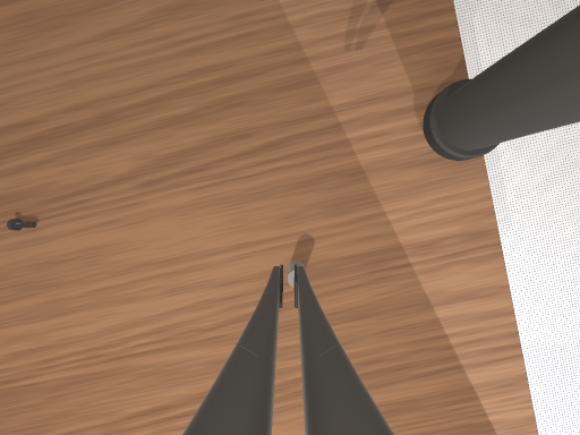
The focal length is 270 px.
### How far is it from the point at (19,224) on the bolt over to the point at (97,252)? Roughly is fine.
around 0.1 meters

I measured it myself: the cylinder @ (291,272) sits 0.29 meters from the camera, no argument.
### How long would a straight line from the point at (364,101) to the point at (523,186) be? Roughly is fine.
around 1.01 meters

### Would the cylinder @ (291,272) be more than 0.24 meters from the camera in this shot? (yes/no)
yes

